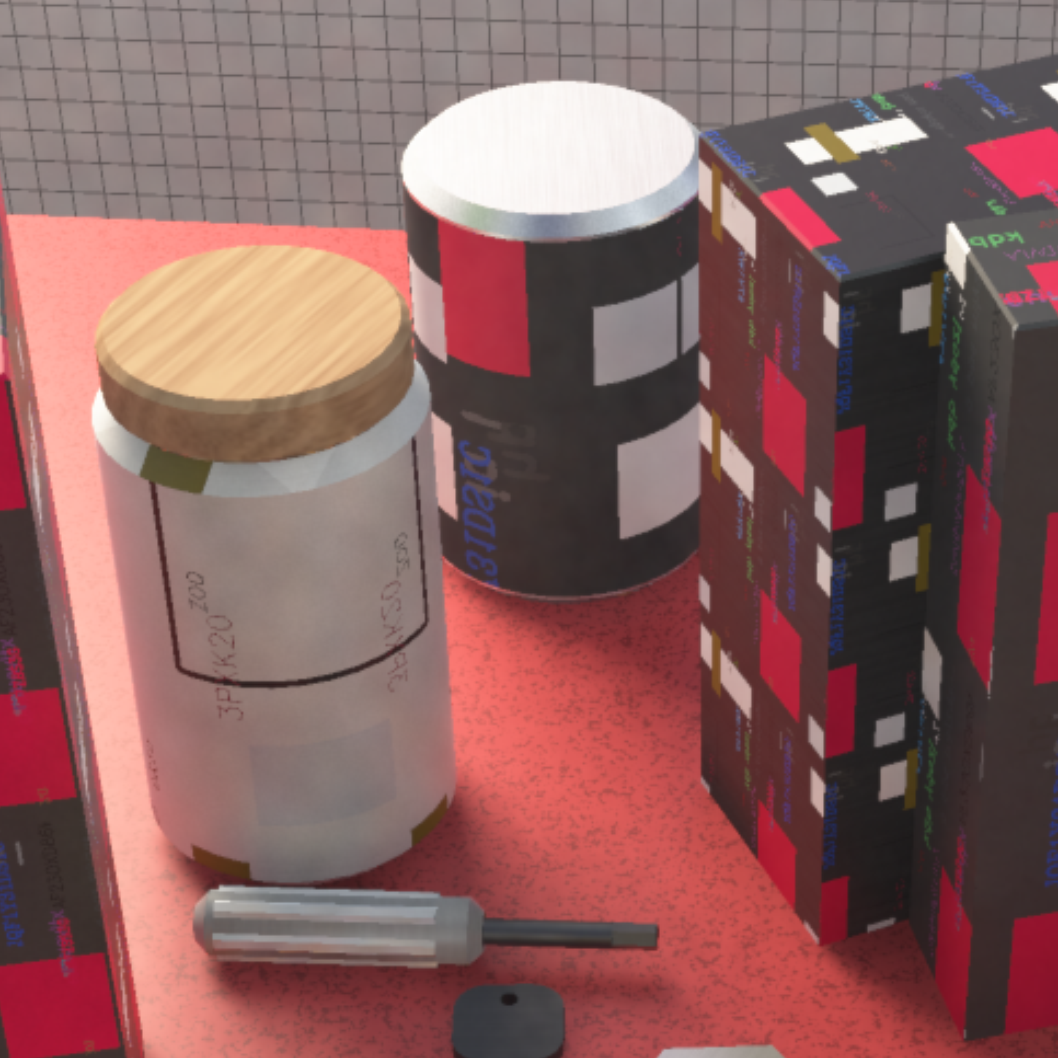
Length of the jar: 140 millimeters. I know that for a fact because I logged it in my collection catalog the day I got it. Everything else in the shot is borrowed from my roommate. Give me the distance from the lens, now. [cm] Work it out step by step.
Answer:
True span = 14.0 cm, as given
Edges: (238, 249), (328, 882)
Apparent span = sqrt((328 - 238)^2 + (882 - 249)^2) = 639 px
Focal length ≈ 3130 px
Depth = focal length * true span / apparent span = 3130 * 14.0 / 639 = 68.6 cm
